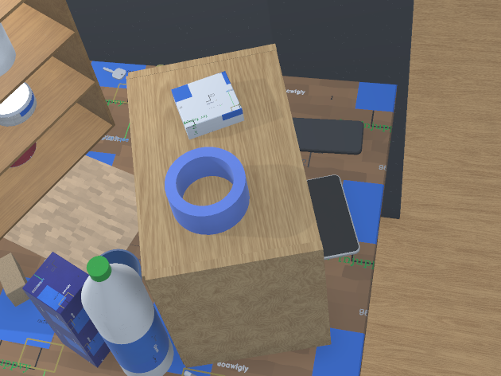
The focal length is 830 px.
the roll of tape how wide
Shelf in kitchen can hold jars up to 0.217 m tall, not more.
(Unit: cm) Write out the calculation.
Depth: about 107.3 cm
Edge pixels: (170, 203), (246, 178)
Apparent span = sqrt((246 - 170)^2 + (203 - 178)^2) = 80 px
Physical span = depth * apparent span / focal length = 107.3 * 80 / 830 = 10.3 cm
